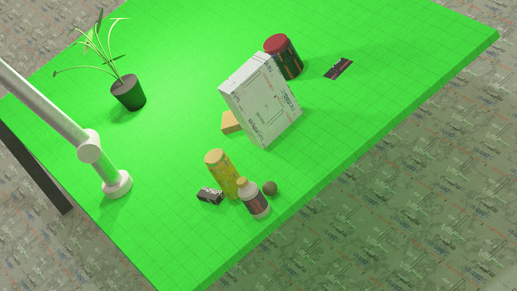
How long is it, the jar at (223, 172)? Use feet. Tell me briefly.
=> I'd put the jar at (223, 172) at 0.5 feet.
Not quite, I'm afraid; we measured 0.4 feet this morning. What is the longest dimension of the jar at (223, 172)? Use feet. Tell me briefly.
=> It's 0.4 feet long.
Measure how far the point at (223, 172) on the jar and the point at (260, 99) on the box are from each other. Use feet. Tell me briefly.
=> It comes to 0.7 feet.
